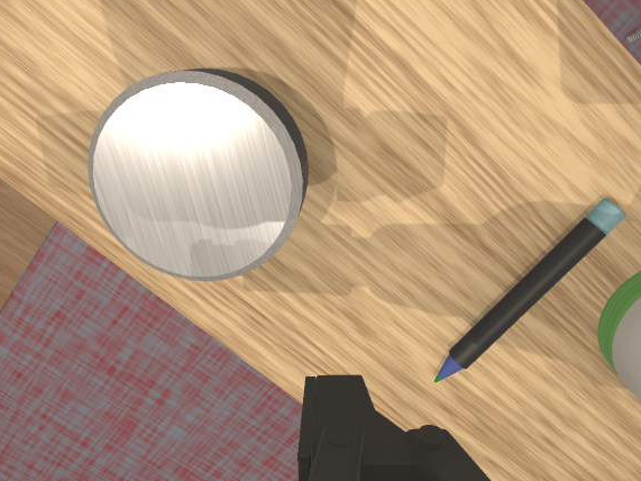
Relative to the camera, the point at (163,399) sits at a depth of 28 cm.
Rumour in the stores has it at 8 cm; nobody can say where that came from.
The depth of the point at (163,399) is 28 cm.
